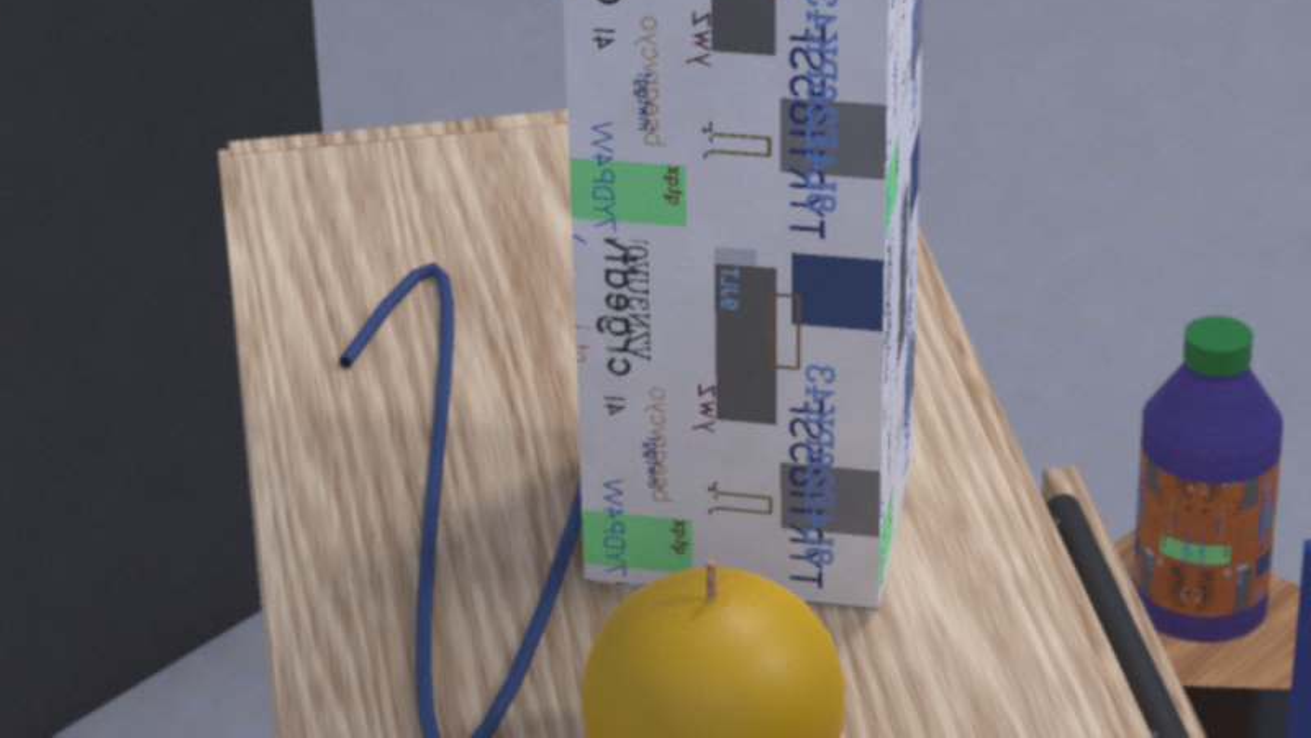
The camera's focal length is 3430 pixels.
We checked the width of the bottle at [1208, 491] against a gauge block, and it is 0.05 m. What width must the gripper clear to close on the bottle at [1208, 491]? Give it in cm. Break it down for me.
Actual size = 5.0 cm (your figure)
Answer: 5.0 cm
